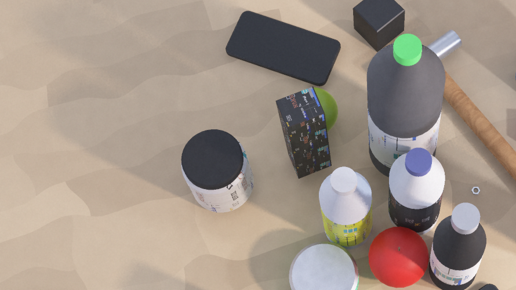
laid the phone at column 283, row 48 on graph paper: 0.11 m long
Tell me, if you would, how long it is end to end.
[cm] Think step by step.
Actual size = 11.0 cm (as stated)
No estimate is needed, so the answer is 11.0 cm.
